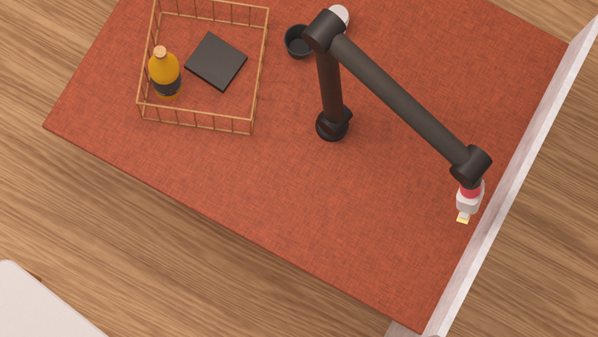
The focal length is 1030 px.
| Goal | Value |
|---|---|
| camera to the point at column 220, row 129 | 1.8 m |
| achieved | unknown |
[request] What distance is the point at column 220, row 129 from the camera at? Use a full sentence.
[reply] The point at column 220, row 129 has a depth from the camera of 2.7 m.
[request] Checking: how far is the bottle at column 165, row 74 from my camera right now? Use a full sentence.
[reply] The range from the camera to the bottle at column 165, row 74 is 2.5 m.
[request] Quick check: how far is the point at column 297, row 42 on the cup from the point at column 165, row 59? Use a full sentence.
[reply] Taking depth into account, the point at column 297, row 42 on the cup and the point at column 165, row 59 are 0.4 m apart.
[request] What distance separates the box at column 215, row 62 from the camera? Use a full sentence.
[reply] The depth of the box at column 215, row 62 is 2.7 m.
